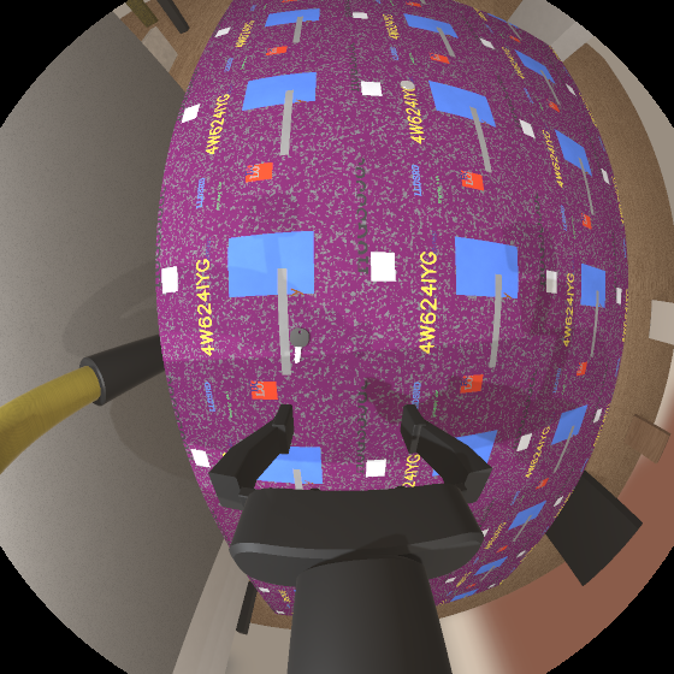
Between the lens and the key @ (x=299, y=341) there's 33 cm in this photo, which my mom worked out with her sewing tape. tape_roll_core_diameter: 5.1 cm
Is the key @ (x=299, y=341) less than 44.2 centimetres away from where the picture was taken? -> yes
